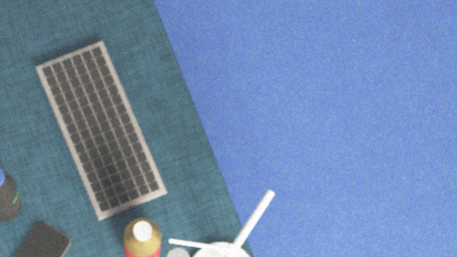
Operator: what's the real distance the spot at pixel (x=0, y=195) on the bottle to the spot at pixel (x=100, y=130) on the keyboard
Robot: 0.27 metres
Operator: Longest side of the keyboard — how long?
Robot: 0.3 metres
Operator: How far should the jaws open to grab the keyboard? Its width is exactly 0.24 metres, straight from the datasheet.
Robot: 0.24 metres
